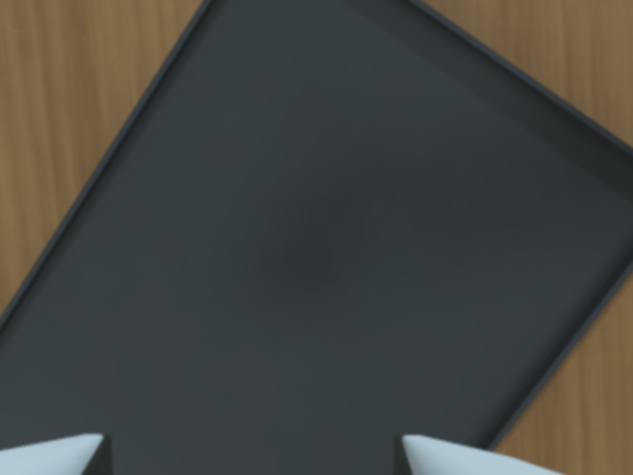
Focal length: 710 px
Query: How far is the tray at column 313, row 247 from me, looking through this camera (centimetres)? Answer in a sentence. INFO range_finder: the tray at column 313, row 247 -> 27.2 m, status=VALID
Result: About 27.2 centimeters, going by the photo. Is 27.2 m a typo?
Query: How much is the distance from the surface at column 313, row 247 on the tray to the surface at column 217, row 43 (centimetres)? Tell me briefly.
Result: roughly 8.5 centimeters
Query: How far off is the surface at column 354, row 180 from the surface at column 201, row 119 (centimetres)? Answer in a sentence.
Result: I'd say 6.2 centimeters.
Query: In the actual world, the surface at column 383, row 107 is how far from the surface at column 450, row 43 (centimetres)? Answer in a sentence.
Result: My estimate is 3.3 centimeters.
